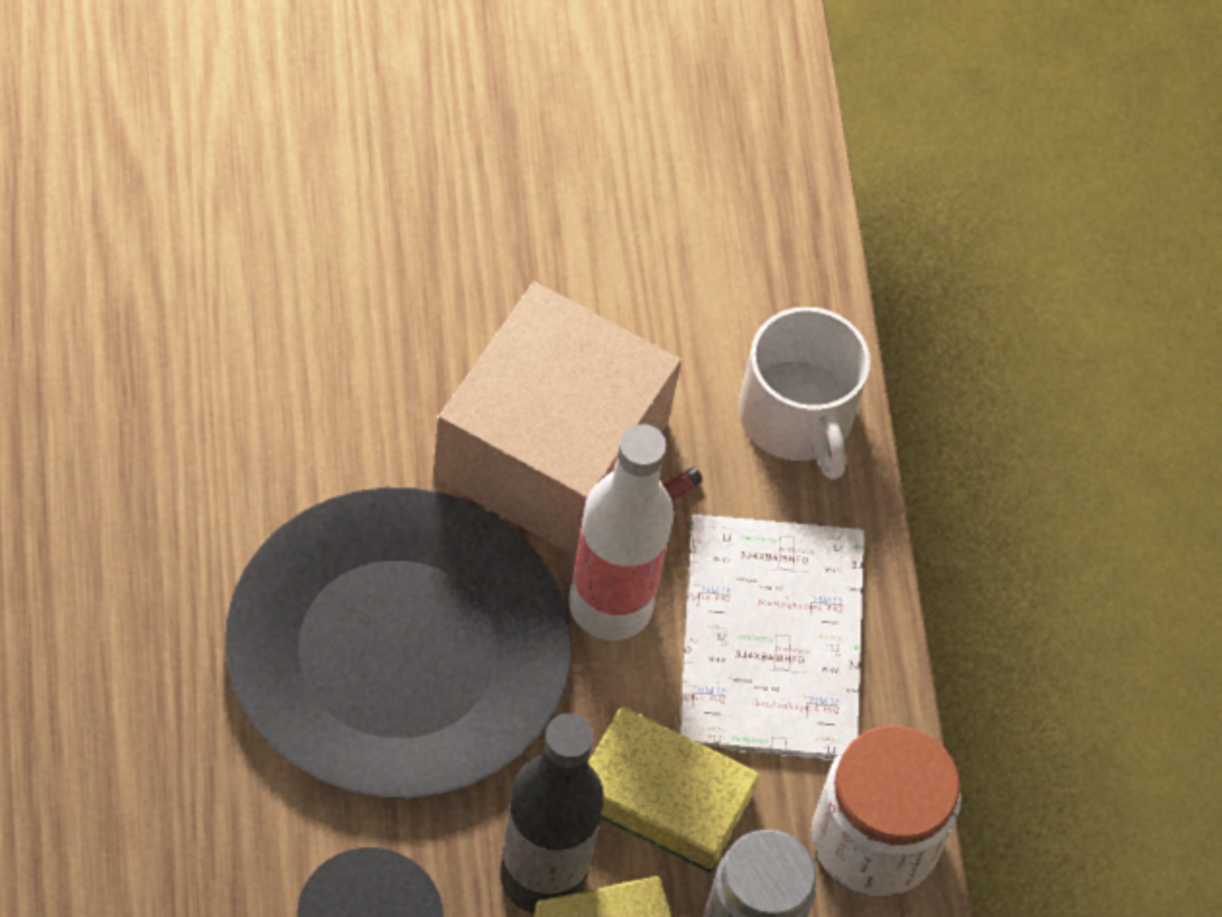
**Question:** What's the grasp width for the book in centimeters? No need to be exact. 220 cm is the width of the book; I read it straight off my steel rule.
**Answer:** It looks closer to 12 cm, so I'd double-check that 220 cm.

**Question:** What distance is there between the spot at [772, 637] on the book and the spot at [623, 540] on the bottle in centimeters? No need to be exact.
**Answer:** 18 cm

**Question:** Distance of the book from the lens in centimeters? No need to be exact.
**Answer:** 247 cm

